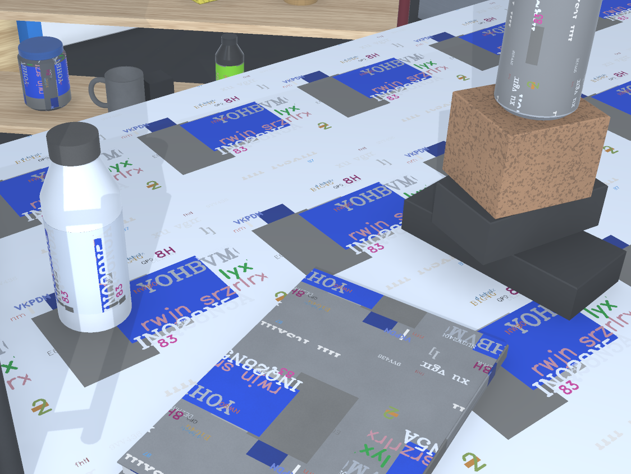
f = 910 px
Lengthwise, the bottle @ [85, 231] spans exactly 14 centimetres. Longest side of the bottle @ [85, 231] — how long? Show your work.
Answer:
Real size ≈ 14.0 cm (given)
No estimate is needed, so the answer is 14.0 cm.
